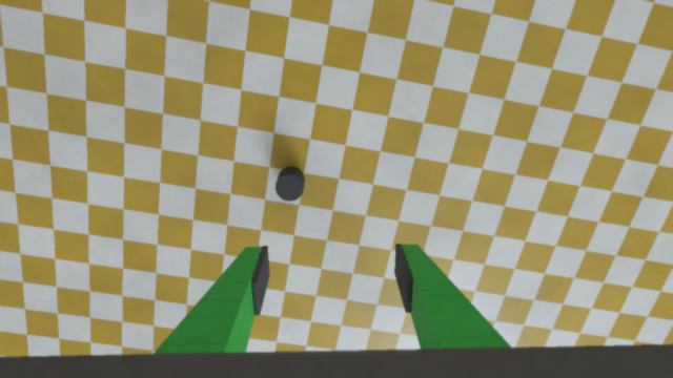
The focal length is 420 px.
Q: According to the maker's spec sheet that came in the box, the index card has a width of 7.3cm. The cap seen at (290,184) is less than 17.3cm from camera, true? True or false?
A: False
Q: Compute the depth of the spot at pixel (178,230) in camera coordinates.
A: 27.6cm or so.
